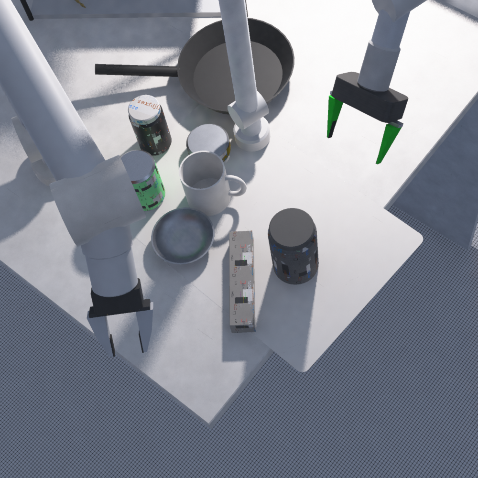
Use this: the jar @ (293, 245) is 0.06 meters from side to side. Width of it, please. 0.06 meters
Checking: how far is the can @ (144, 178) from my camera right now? around 1.18 meters
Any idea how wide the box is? around 0.03 meters
